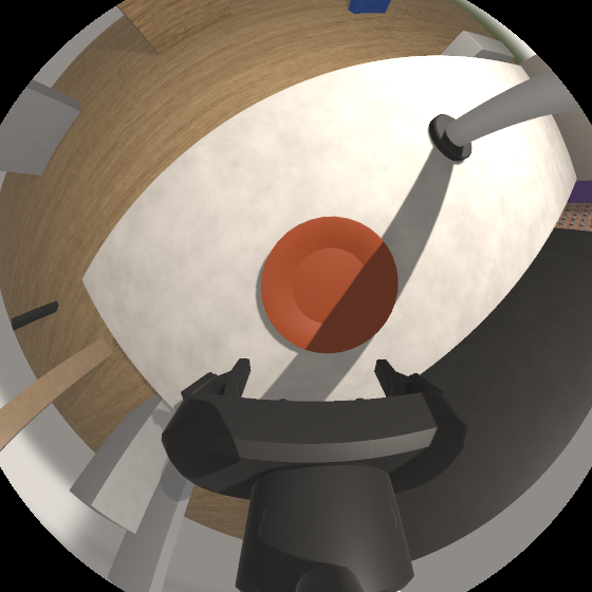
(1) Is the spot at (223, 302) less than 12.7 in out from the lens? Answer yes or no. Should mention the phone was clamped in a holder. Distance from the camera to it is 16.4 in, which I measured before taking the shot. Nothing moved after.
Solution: No
